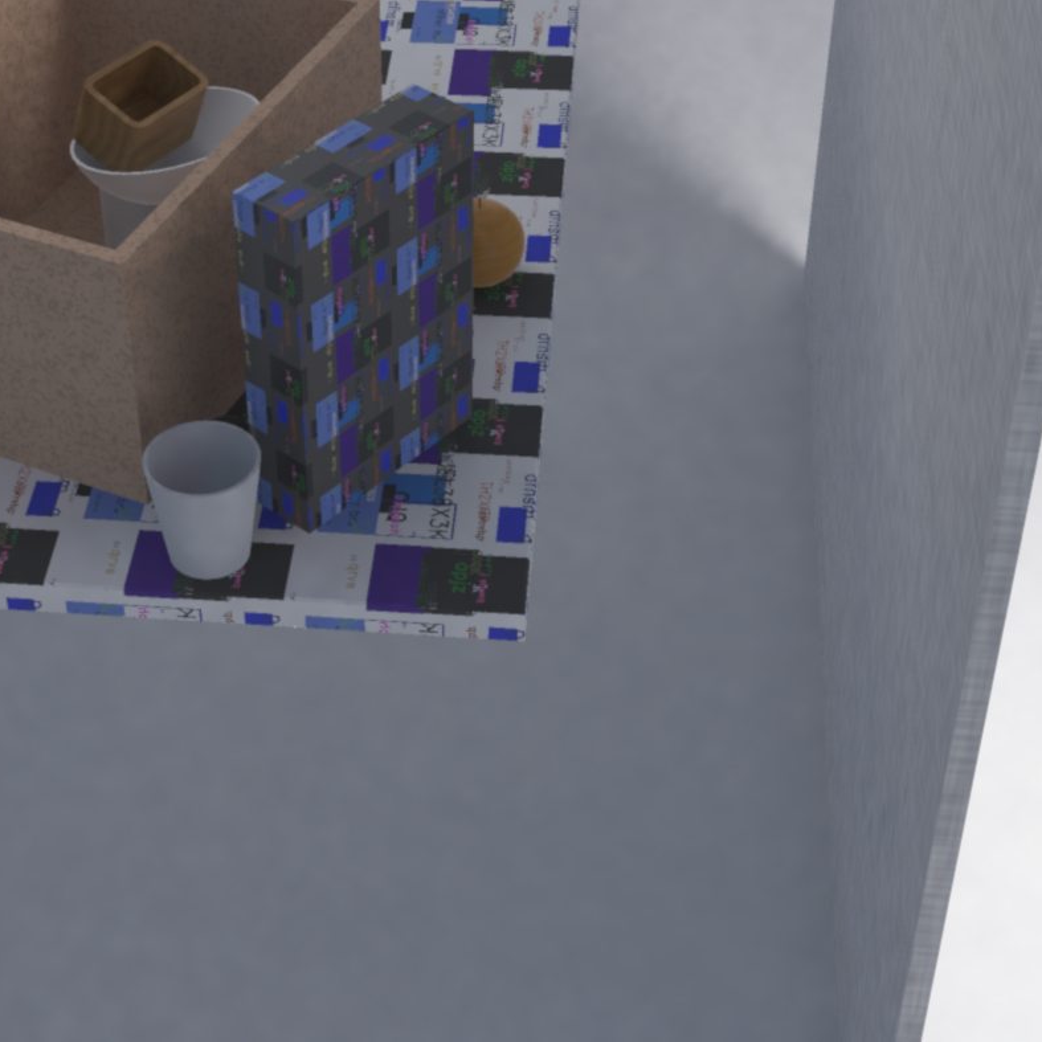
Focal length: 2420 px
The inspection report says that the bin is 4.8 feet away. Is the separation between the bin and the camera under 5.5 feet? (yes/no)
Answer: Yes
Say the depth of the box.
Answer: Approximately 4.1 feet
